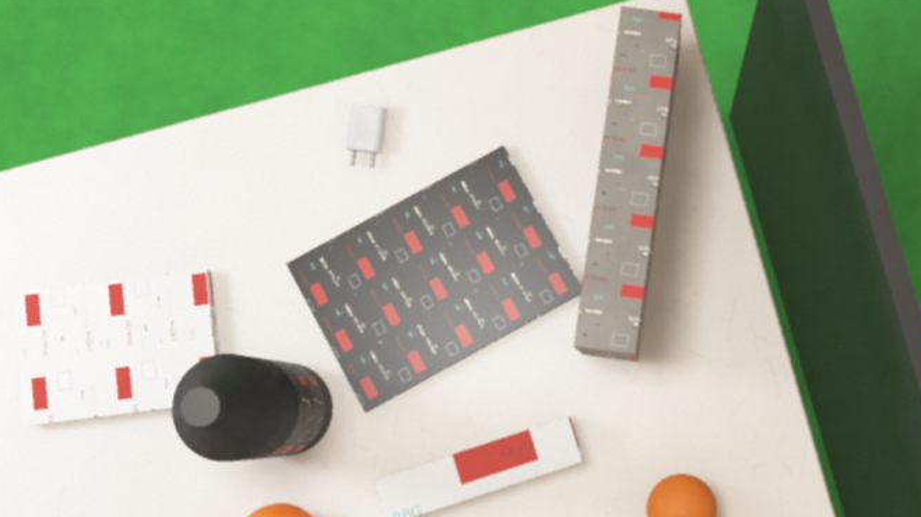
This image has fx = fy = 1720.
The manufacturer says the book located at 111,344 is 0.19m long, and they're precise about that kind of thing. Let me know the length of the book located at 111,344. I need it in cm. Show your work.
Real span: about 19.0 cm (given)
Answer: 19.0 cm
